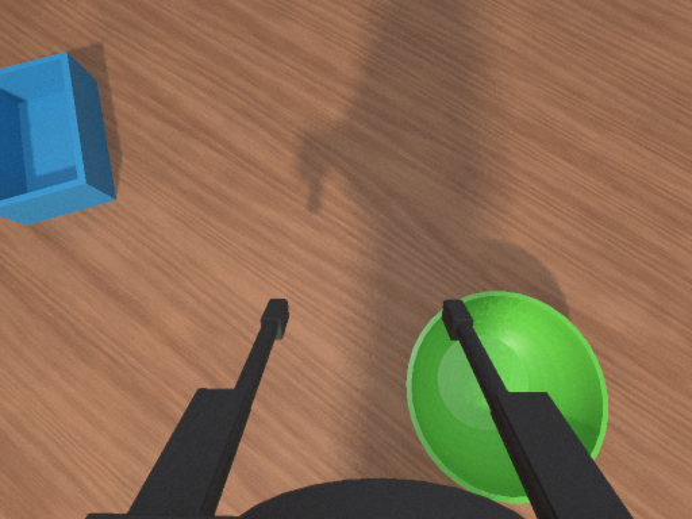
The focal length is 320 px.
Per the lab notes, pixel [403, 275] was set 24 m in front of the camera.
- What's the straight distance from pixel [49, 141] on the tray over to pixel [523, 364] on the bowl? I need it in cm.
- 41 cm.
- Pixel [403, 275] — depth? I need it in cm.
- It looks closer to 24.2 cm, so I'd double-check that 24 m.
